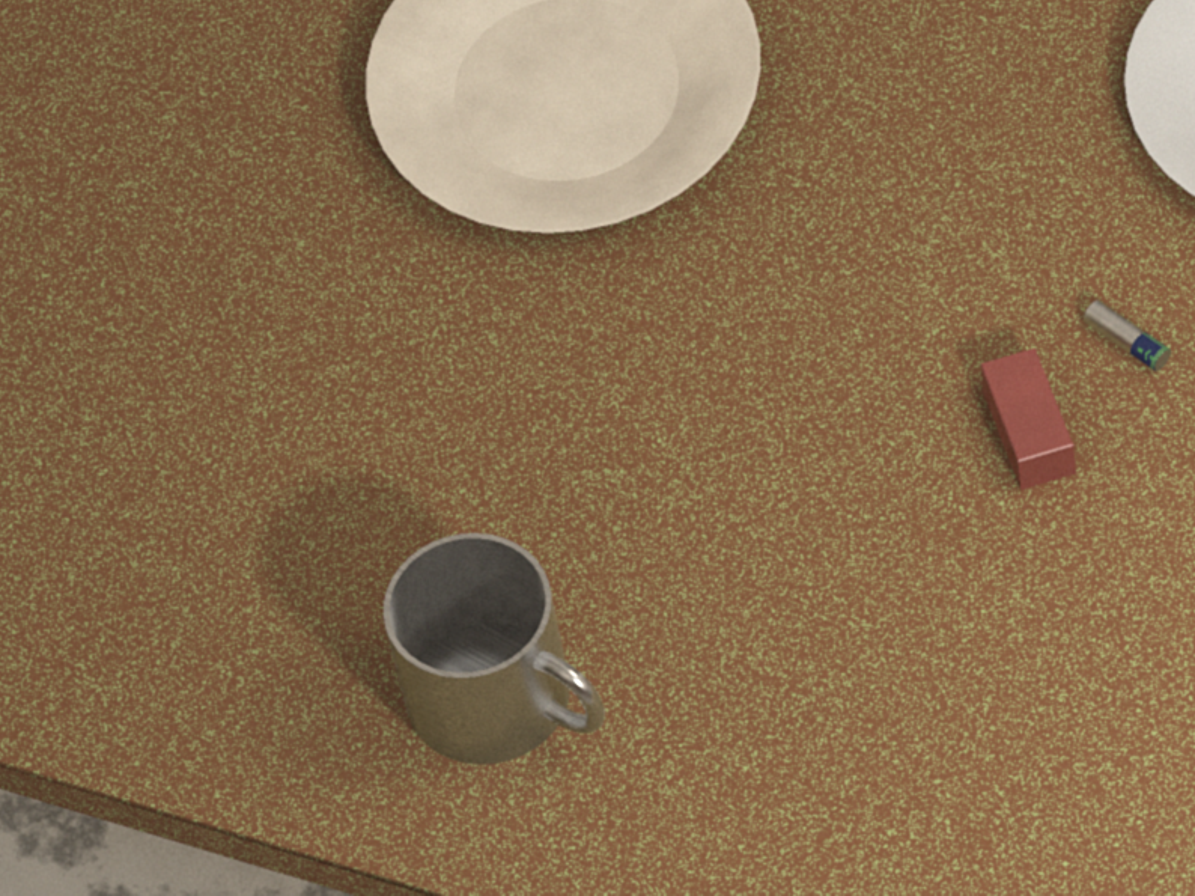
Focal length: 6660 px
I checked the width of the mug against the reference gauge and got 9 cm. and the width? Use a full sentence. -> The physical width of the mug comes out to 9 cm.
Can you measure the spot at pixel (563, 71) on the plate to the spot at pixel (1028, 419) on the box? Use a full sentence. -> The Euclidean distance from the spot at pixel (563, 71) on the plate to the spot at pixel (1028, 419) on the box measures 38 cm.
